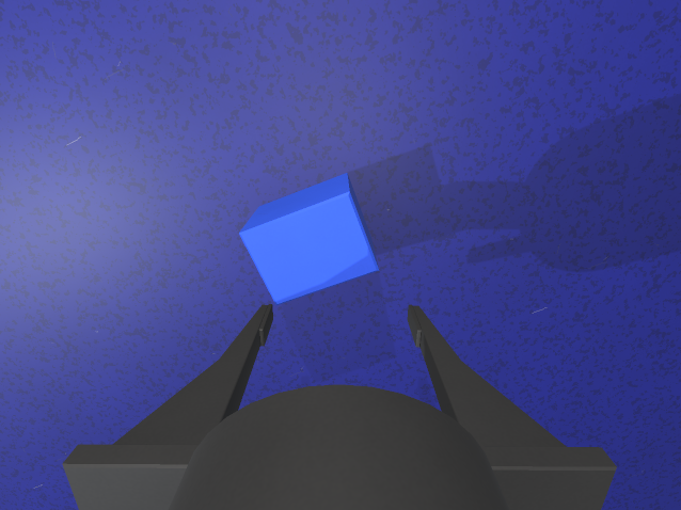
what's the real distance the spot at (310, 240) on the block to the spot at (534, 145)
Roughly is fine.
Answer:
12 centimeters.
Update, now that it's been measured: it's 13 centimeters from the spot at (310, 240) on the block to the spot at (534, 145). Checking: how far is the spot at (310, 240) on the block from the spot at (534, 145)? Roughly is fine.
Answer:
13 centimeters.
